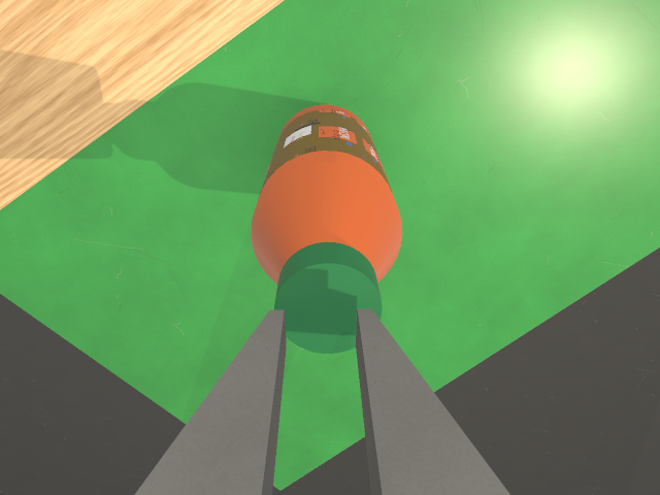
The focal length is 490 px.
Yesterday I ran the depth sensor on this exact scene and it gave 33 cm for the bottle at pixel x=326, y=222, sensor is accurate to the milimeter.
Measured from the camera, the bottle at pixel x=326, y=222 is 33 cm away.
